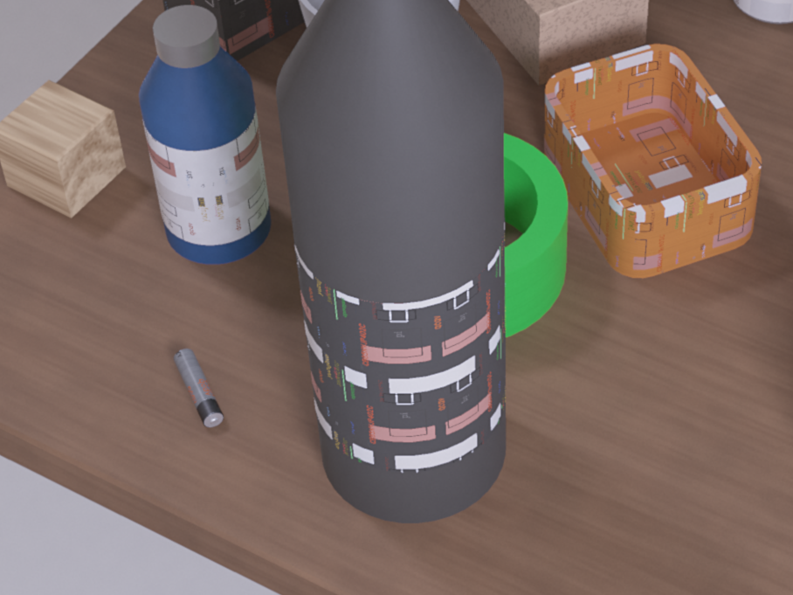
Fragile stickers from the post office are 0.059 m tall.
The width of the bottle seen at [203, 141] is 0.055 m.
